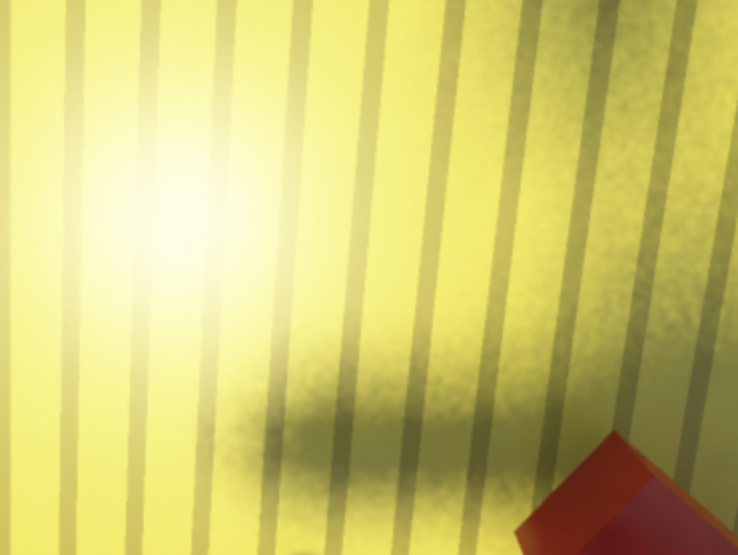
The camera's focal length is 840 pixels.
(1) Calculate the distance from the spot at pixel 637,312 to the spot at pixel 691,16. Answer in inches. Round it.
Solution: 3 in
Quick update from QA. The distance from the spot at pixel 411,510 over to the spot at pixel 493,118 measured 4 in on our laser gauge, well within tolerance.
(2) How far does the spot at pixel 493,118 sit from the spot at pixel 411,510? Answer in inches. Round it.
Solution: 4 in
